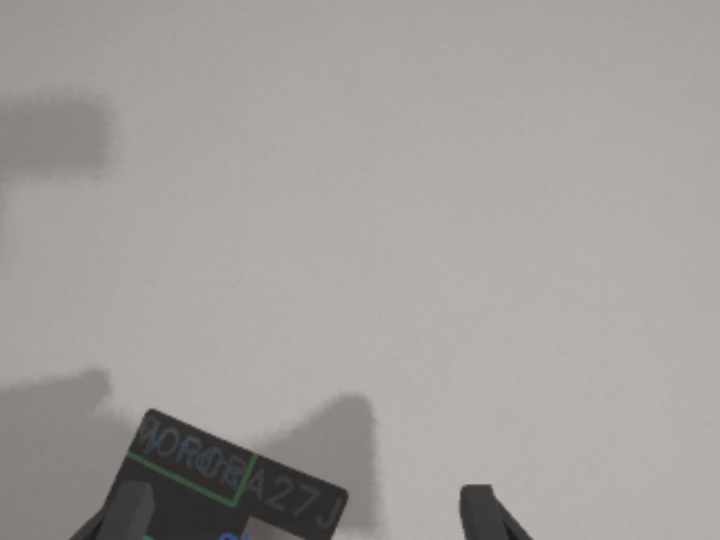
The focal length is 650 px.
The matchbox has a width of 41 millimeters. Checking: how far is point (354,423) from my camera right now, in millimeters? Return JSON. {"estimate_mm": 215}
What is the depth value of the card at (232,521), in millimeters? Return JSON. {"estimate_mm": 207}
